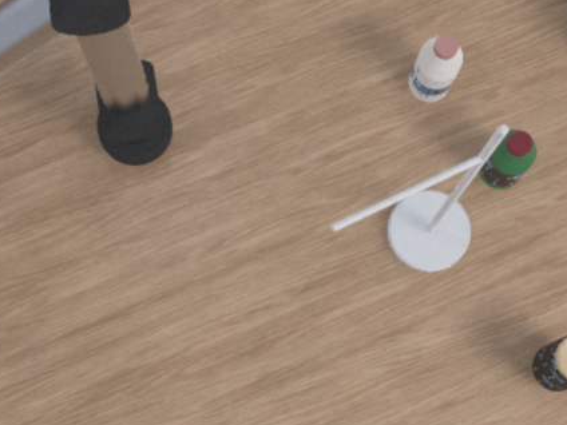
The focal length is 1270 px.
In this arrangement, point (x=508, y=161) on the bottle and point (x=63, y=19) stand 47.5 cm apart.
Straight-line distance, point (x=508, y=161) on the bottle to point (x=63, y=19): 47.5 cm.
